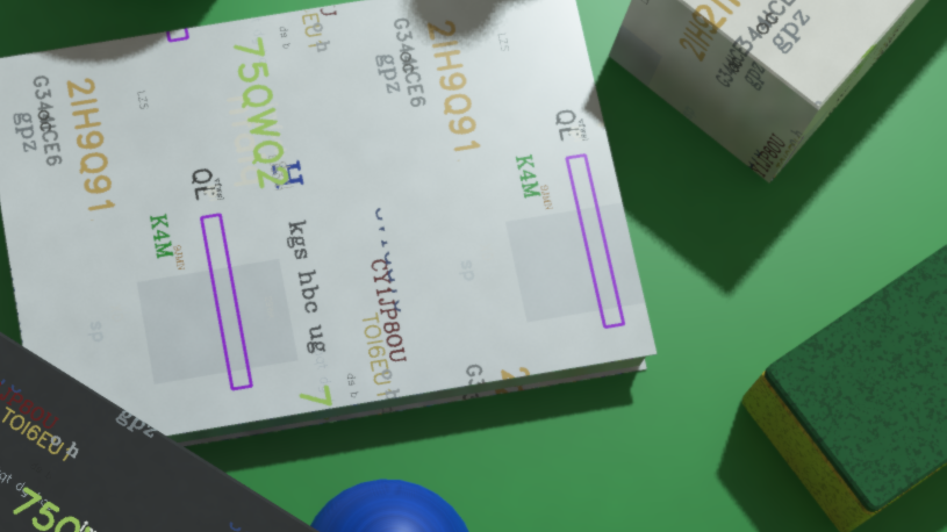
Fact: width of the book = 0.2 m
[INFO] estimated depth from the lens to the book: 1.131 m.
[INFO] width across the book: 0.2 m.
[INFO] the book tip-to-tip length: 0.289 m.
